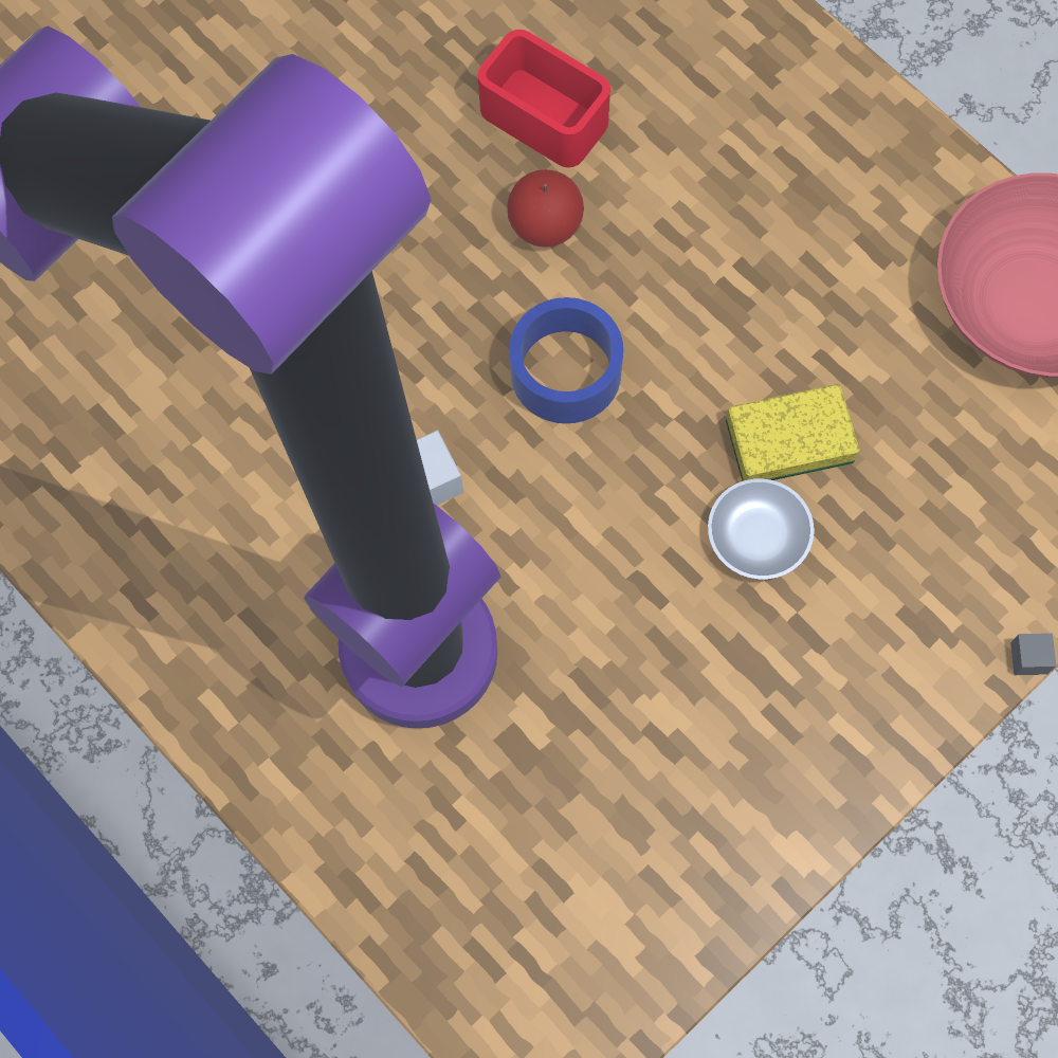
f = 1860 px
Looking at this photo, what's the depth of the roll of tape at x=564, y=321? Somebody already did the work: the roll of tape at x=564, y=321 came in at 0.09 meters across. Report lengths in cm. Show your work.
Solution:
Real span: about 9.0 cm (given)
Edge pixels: (510, 360), (622, 360)
Apparent span = 622 - 510 = 112 px
Distance = focal length * real span / apparent span = 1860 * 9.0 / 112 = 149.5 cm
